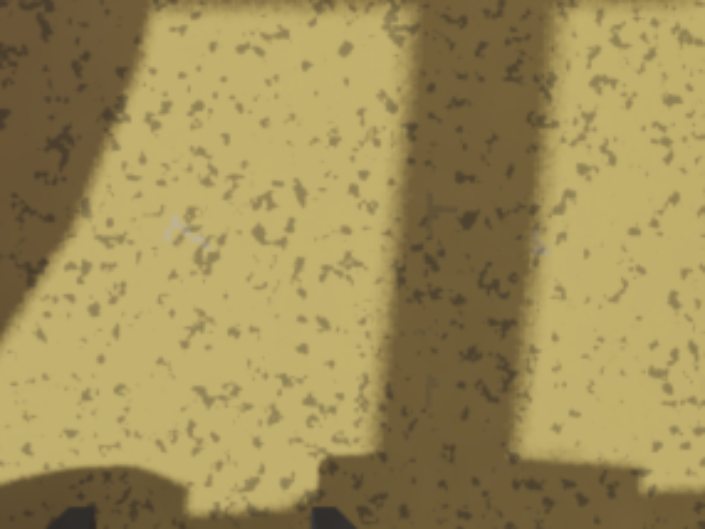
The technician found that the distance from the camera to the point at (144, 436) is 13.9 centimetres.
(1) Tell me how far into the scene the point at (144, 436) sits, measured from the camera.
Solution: 13.9 centimetres
